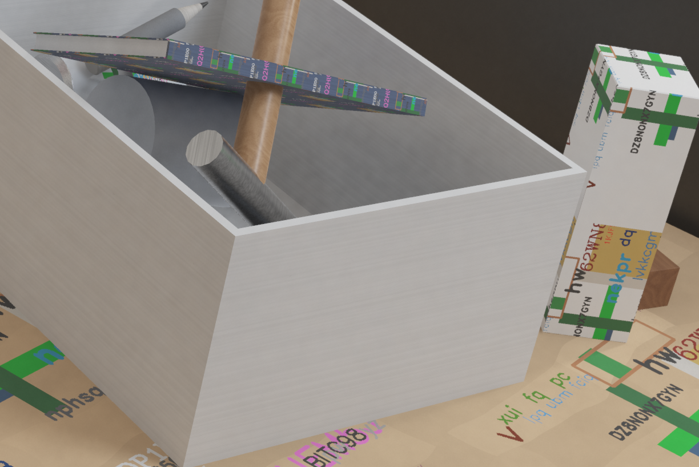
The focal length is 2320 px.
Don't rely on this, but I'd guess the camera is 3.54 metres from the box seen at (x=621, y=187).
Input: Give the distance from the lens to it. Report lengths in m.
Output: 1.66
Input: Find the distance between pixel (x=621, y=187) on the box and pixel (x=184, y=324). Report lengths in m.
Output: 0.39
